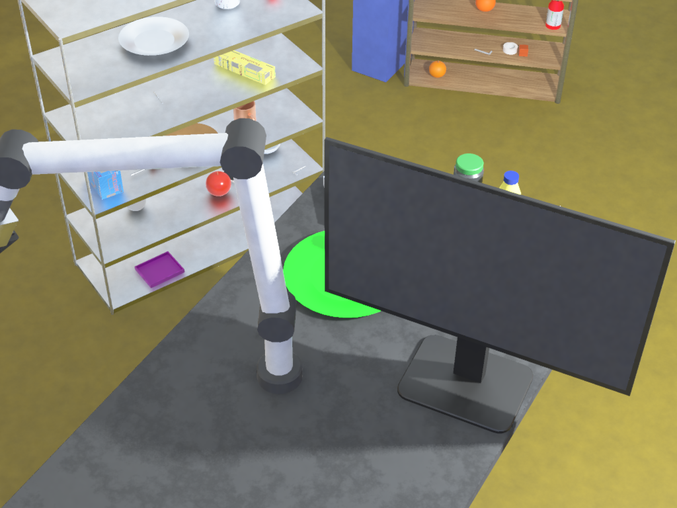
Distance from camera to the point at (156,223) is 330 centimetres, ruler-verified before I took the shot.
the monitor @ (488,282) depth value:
187 centimetres
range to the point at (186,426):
199 centimetres
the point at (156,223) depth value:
330 centimetres
